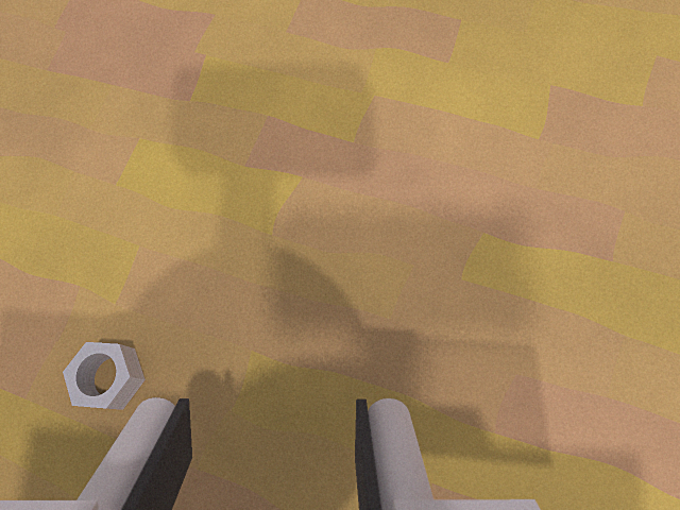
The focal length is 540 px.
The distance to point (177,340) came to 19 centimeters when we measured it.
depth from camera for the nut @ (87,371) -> 18.5 centimeters
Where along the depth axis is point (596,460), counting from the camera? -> 16.2 centimeters
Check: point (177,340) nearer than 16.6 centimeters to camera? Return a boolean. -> False
